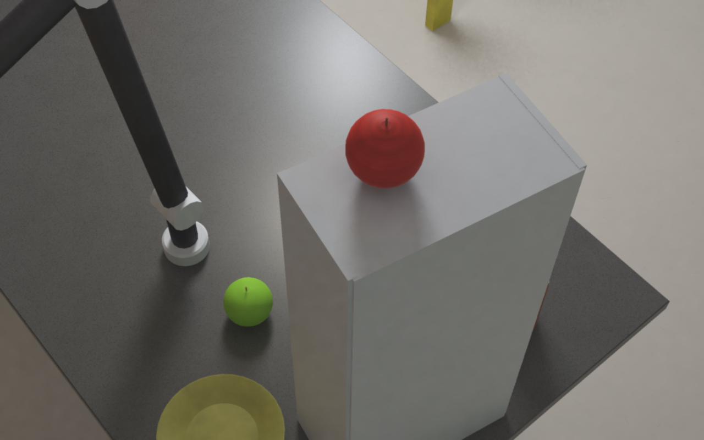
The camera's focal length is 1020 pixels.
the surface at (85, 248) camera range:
1.82 metres
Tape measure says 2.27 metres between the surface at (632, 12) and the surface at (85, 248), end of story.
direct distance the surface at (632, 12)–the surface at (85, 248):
2.27 metres
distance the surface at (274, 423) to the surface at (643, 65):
2.15 metres
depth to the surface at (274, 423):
1.62 metres
